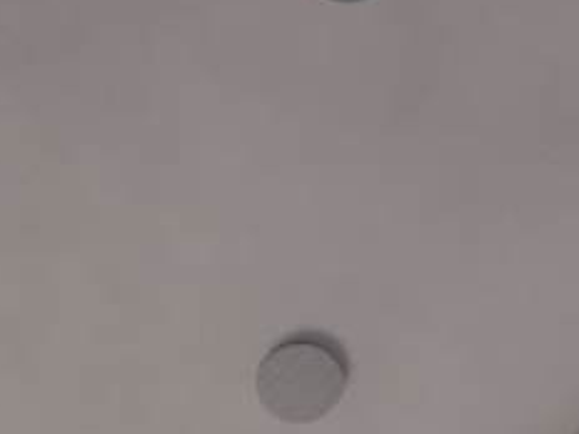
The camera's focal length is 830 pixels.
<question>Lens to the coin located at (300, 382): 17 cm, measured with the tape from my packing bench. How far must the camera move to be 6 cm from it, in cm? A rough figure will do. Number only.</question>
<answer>11</answer>
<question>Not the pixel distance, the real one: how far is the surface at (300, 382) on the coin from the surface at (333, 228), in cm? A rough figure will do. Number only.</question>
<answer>3</answer>
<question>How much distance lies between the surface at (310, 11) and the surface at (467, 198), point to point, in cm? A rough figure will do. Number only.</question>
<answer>5</answer>
